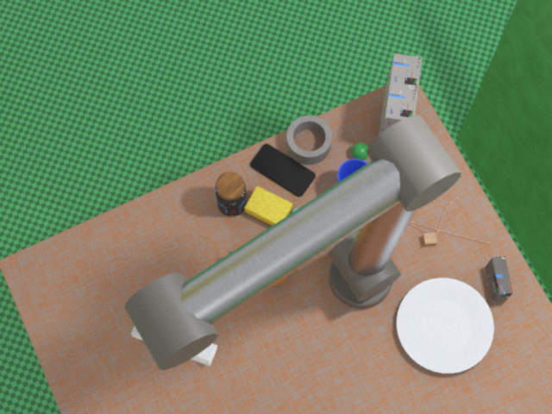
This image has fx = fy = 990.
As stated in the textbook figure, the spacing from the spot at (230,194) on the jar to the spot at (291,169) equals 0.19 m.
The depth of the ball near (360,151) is 2.1 m.
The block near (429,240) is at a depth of 2.05 m.
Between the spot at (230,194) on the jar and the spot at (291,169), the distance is 0.19 m.
